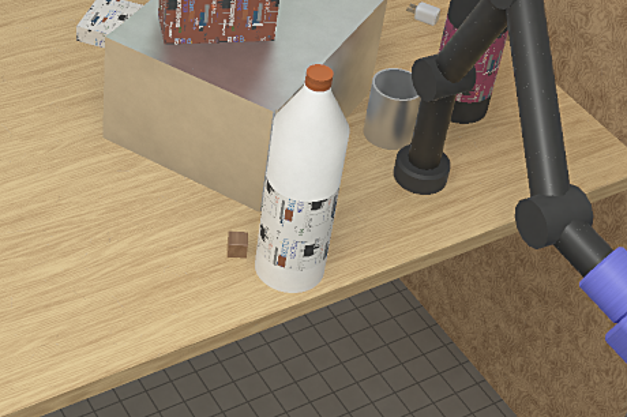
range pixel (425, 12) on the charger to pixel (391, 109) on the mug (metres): 0.3
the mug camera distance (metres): 1.8
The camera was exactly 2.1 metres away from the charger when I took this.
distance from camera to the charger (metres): 2.1
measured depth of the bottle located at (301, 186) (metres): 1.5
